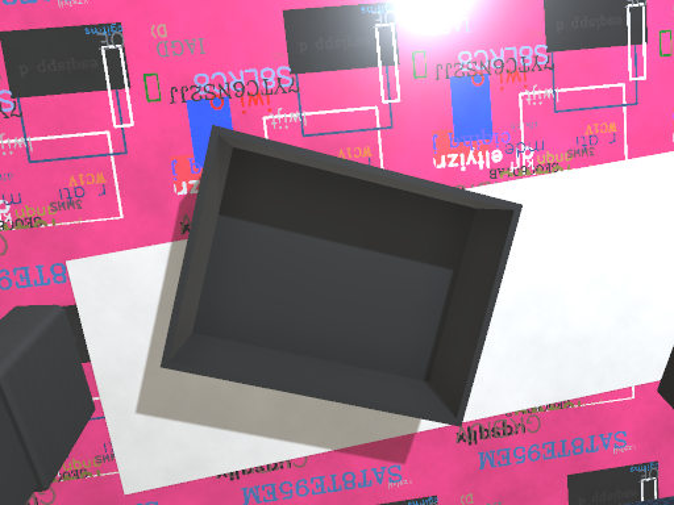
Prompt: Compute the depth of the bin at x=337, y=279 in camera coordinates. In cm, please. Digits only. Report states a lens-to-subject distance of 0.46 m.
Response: 46

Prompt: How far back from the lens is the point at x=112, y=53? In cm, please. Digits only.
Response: 42.5

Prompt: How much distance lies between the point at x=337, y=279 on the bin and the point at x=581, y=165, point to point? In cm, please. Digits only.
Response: 27.6

